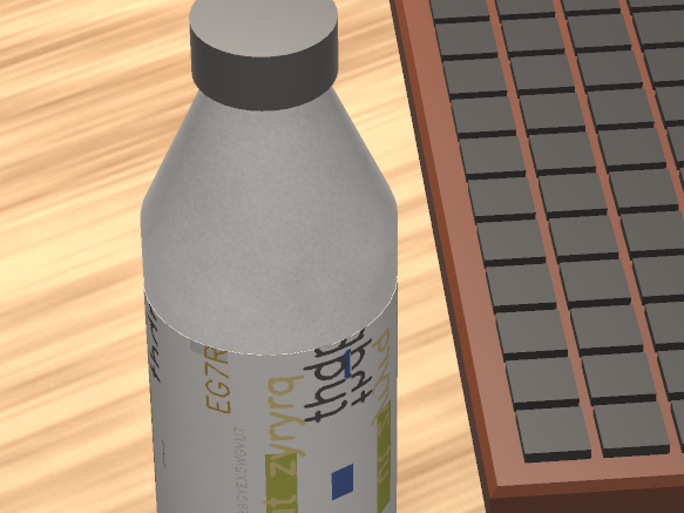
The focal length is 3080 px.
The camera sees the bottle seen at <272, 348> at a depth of 63.8 centimetres.
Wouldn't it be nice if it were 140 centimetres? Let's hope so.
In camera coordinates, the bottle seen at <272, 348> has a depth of 63.8 centimetres.
